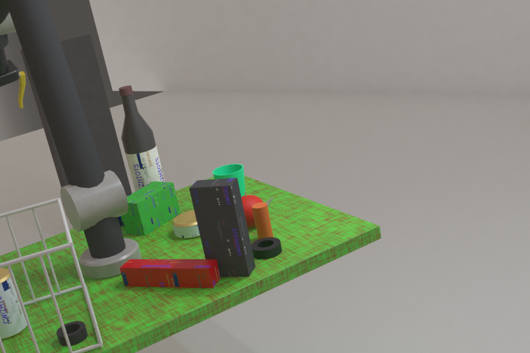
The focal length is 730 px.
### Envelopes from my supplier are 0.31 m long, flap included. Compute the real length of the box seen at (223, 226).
0.19 m.

